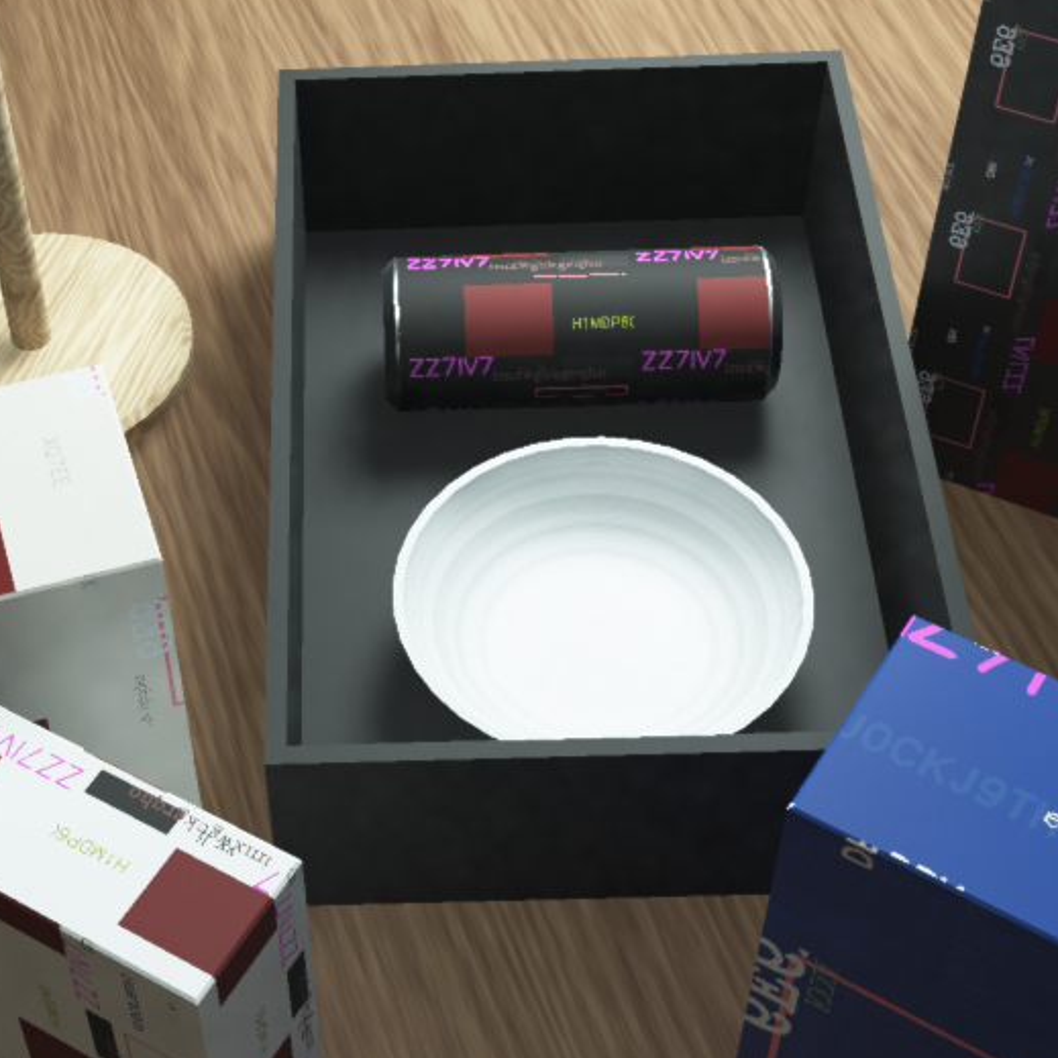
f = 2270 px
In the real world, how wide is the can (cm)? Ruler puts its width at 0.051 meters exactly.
5.1cm
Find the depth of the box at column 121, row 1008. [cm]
approx. 47.8cm
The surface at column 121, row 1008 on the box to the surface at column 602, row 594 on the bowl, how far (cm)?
approx. 30.8cm
